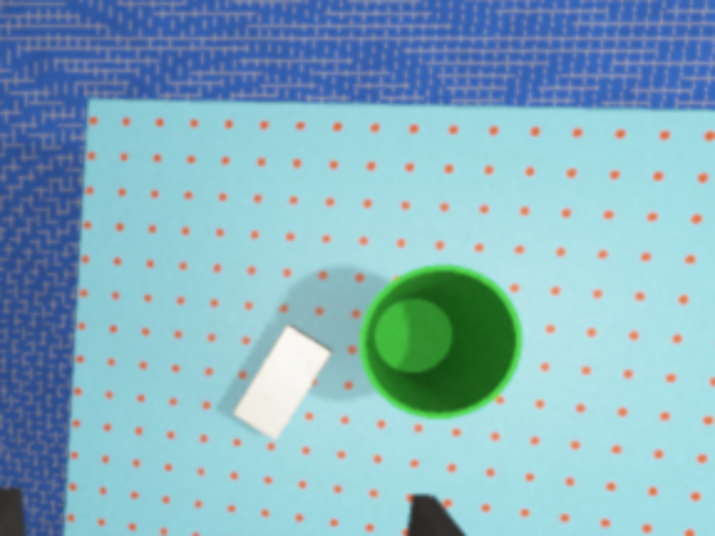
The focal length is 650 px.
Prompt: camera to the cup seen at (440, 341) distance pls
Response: About 45.6 cm

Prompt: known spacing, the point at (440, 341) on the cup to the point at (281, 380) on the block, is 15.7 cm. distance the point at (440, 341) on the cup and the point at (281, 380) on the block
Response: 15.7 cm

